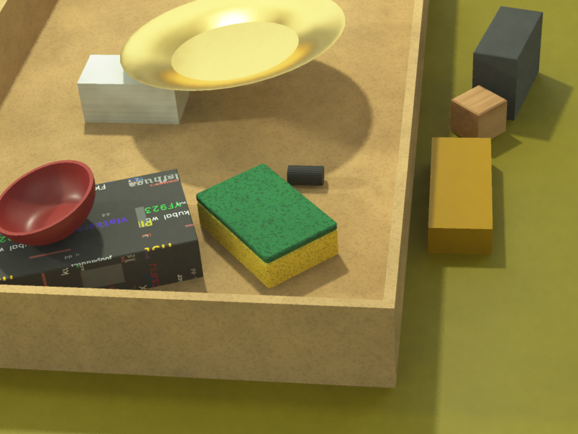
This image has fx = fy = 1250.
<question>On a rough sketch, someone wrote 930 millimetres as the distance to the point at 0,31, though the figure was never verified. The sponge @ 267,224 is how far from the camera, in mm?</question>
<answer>959</answer>
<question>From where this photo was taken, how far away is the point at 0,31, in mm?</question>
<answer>1171</answer>
